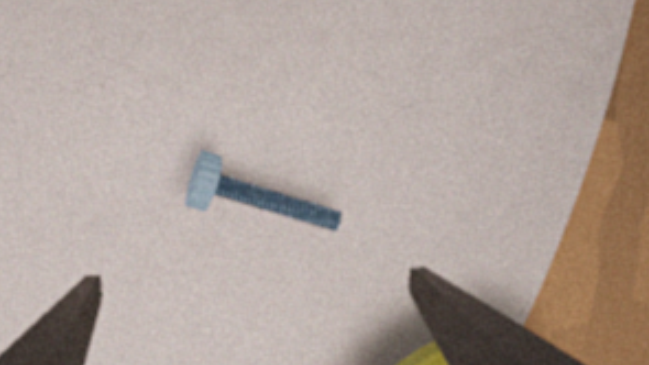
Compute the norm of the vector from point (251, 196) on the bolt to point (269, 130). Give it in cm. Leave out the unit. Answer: 3.1
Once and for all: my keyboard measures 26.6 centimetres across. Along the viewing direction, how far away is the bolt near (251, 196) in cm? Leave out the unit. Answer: 24
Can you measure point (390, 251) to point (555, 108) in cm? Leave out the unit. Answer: 10.9
